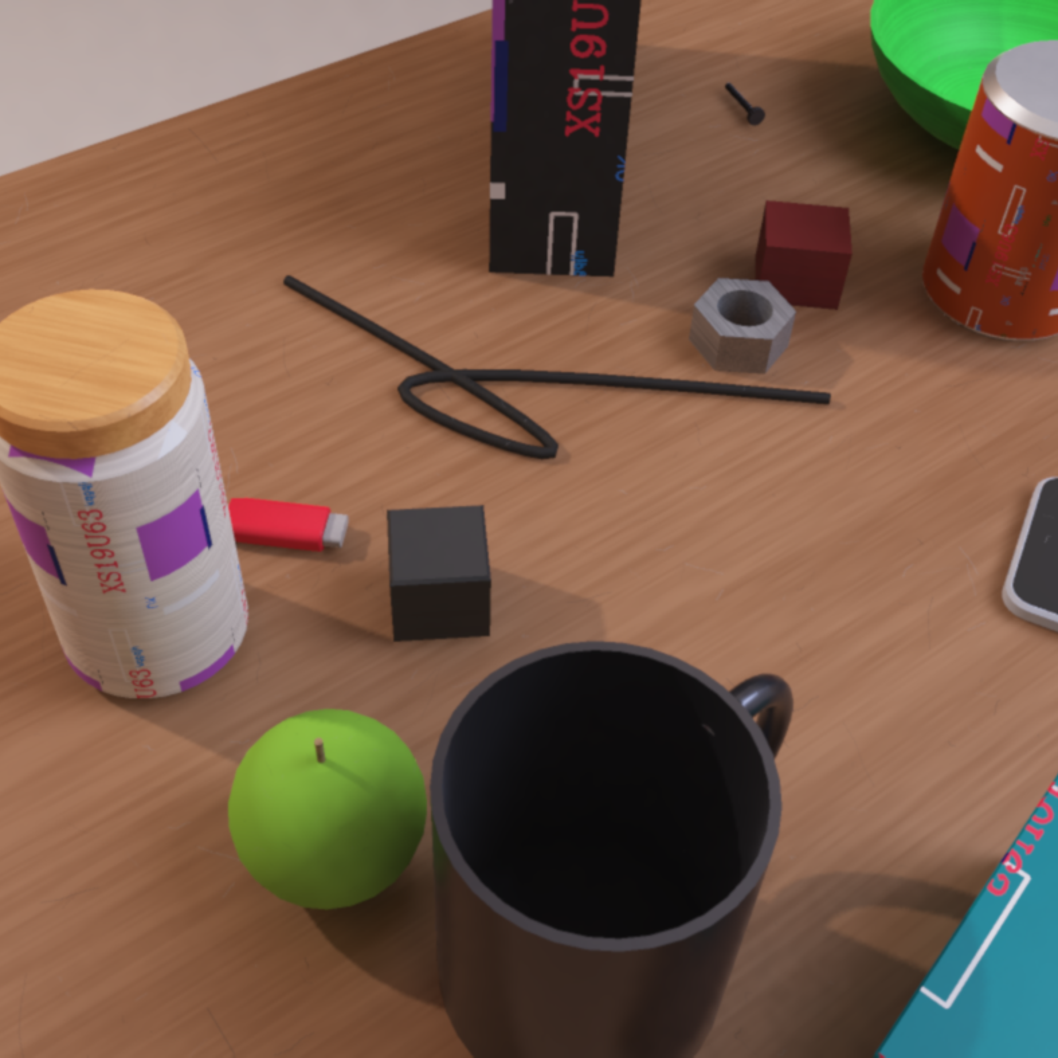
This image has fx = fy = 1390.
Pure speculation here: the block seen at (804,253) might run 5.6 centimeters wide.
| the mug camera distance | 45.1 centimeters. |
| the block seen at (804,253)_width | 4.1 centimeters. |
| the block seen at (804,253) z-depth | 61.6 centimeters. |
